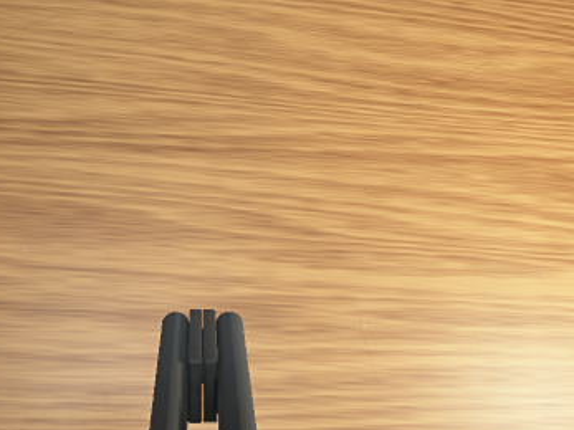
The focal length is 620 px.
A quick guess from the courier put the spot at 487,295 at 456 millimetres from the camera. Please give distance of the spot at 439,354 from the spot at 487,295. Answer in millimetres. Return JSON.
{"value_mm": 46}
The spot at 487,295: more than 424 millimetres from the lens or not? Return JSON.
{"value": false}
